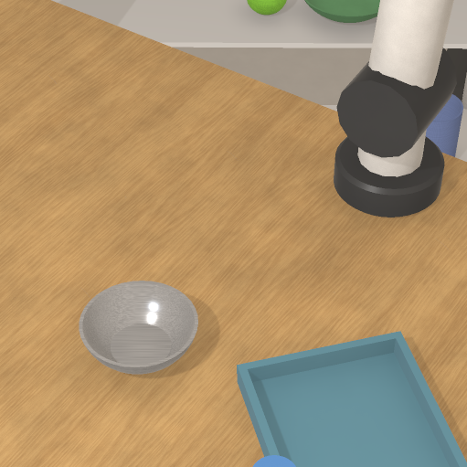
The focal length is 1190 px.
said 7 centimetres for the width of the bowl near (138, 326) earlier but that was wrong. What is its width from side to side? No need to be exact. About 10 centimetres
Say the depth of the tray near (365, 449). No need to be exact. About 94 centimetres
